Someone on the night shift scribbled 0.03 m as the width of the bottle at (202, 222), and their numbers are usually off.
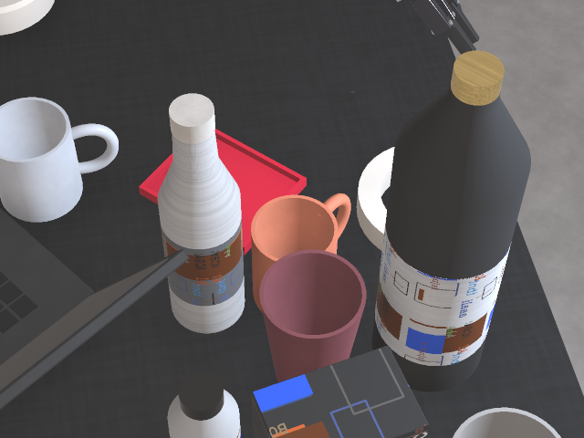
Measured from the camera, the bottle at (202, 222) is 0.84 m away.
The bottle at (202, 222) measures 0.06 m across.
